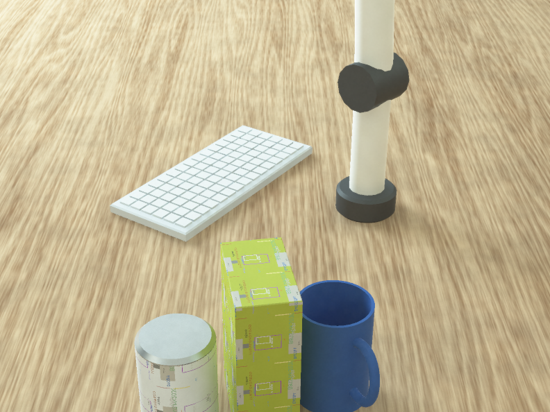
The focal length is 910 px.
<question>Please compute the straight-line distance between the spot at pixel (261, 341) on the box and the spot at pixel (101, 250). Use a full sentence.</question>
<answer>In the real scene, the spot at pixel (261, 341) on the box and the spot at pixel (101, 250) are separated by 0.414 metres, point to point.</answer>
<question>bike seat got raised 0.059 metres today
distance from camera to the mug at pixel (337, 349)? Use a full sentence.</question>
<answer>Seen from the camera, the mug at pixel (337, 349) lies at a depth of 0.852 metres.</answer>
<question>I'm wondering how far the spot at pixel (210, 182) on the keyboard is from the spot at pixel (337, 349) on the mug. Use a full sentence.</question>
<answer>Measured in 3D, the distance from the spot at pixel (337, 349) on the mug to the spot at pixel (210, 182) on the keyboard is 0.47 metres.</answer>
